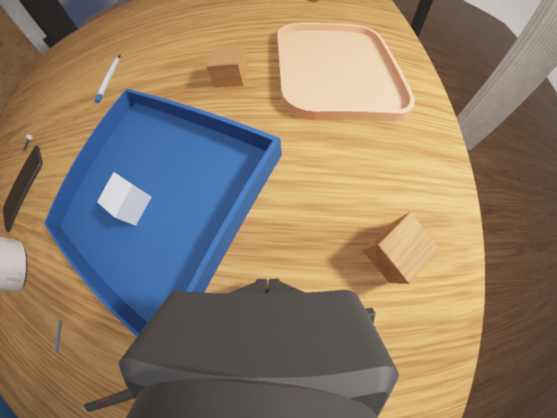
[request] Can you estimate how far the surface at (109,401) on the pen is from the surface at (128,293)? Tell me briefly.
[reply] I get 12 cm.
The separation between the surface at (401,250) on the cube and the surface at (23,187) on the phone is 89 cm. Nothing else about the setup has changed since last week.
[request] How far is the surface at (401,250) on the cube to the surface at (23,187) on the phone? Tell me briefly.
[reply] Straight line: 89 cm.
